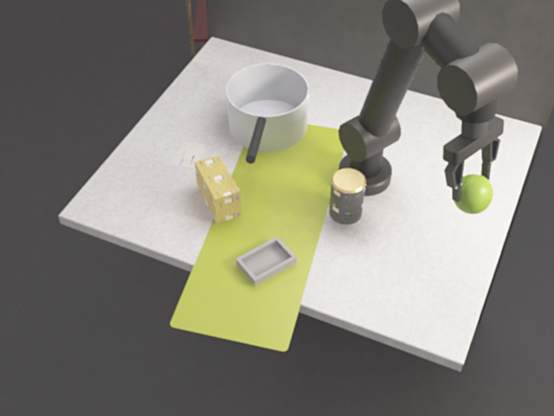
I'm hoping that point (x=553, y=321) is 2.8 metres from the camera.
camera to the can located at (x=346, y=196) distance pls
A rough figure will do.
1.6 metres.
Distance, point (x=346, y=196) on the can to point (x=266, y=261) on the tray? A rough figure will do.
0.2 metres.
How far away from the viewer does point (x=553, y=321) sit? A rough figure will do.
2.6 metres.
